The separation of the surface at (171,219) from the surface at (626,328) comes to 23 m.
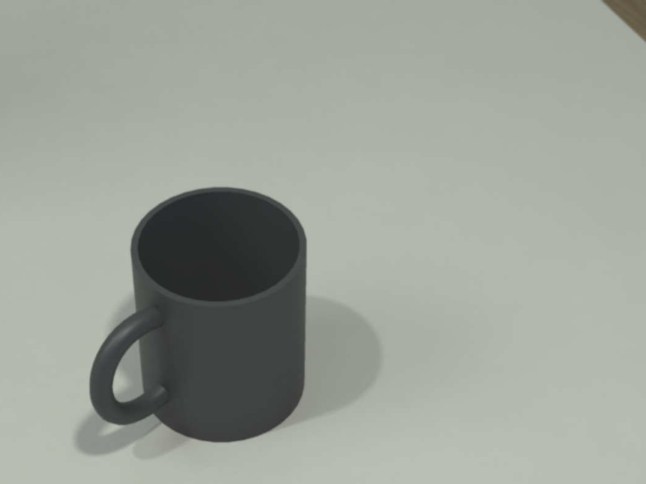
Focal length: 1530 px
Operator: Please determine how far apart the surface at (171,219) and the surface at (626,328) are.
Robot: That 23 m doesn't fit this picture. I'd estimate 22.8 cm.
